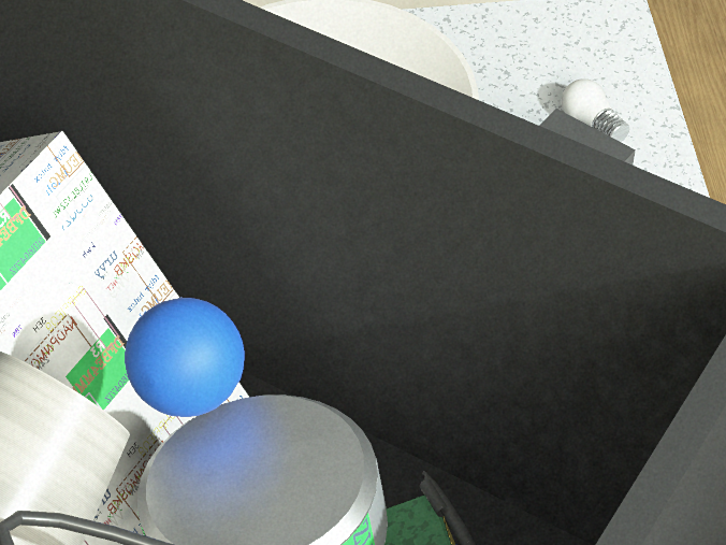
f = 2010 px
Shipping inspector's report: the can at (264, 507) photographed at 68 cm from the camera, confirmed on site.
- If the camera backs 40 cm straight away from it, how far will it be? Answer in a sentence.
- Going by the figure you gave, it's 108 cm.
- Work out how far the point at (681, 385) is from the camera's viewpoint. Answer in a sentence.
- Along the camera's viewing axis, the point at (681, 385) is 74.9 cm out.
